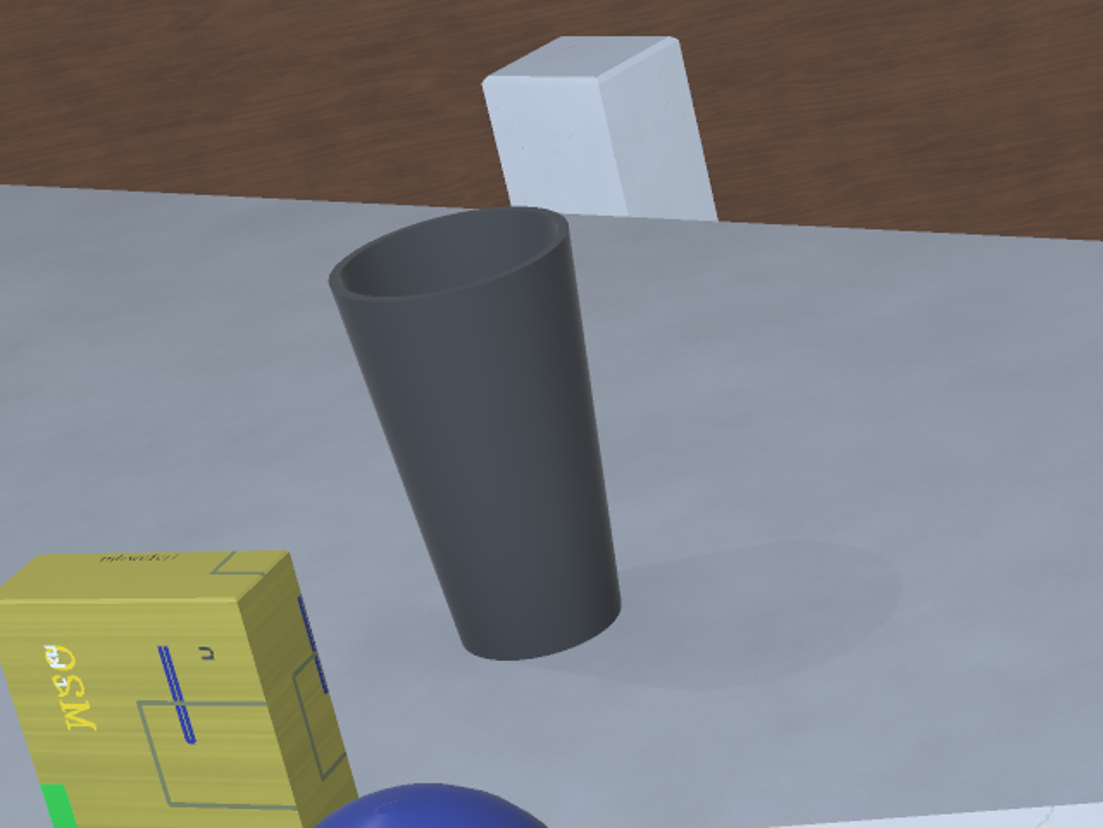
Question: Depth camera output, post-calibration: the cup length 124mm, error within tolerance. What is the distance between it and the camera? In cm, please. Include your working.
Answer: Actual size ≈ 12.4 cm (your figure)
Edge pixels: (435, 218), (590, 638)
Size in the image = √((590 − 435)² + (638 − 218)²) = 448 px
Focal length ≈ 3160 px
Distance from the camera = focal length × actual size / size in the image = 3160 × 12.4 / 448 = 87.5 cm
